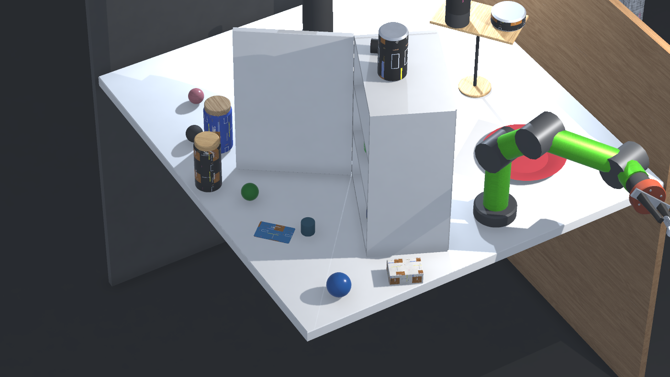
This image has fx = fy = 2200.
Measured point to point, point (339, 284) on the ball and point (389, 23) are 60 centimetres apart.
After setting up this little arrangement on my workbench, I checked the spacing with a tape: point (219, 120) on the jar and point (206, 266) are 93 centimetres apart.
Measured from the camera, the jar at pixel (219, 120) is 526 centimetres away.
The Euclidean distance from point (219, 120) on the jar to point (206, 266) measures 93 centimetres.
